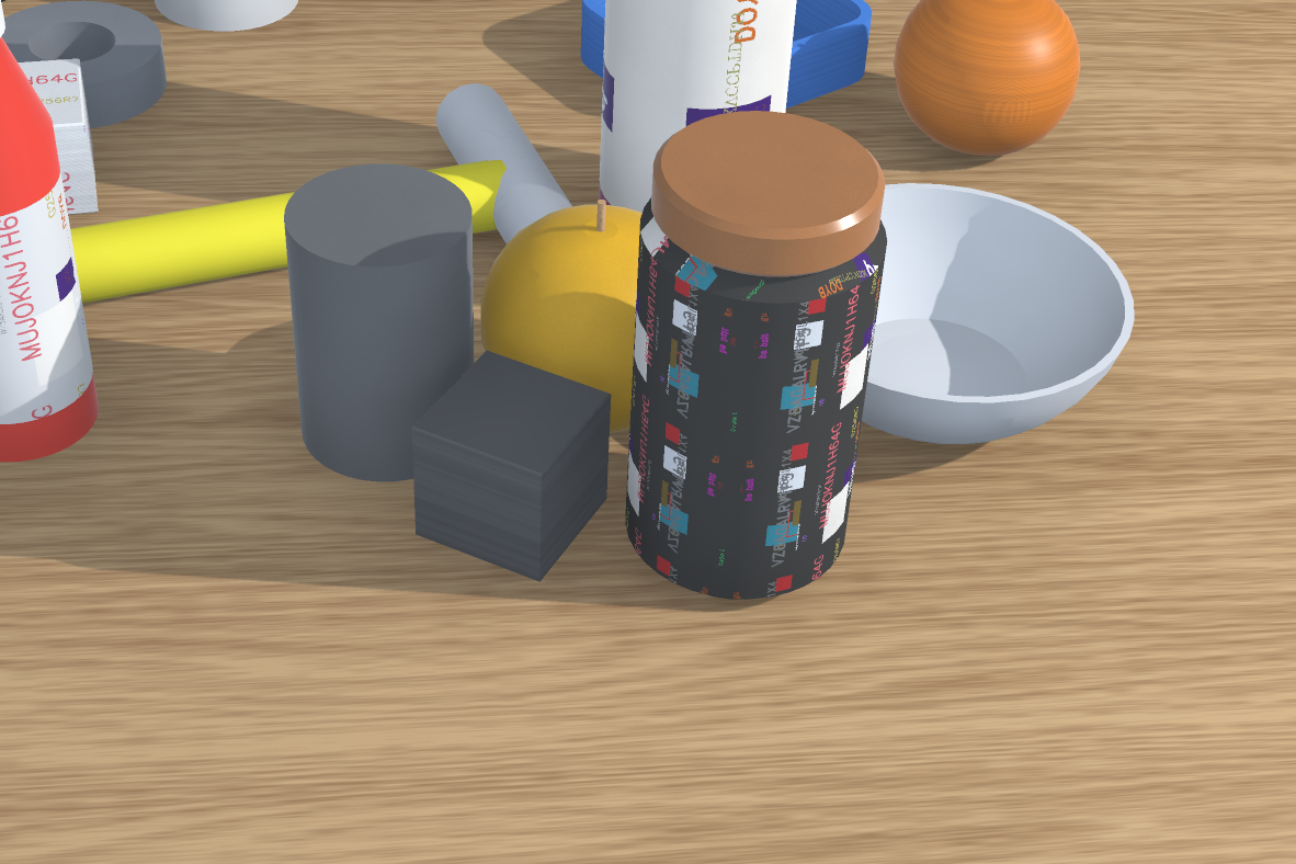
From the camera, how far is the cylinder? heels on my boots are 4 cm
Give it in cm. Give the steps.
Actual span: about 9.7 cm
Endpoints: (377, 163), (381, 480)
Span in pixels = sqrt((381 - 377)^2 + (480 - 163)^2) = 317 px
Focal length: about 2040 px
Distance from the camera = focal length * actual span / span in pixels = 2040 * 9.7 / 317 = 62.4 cm
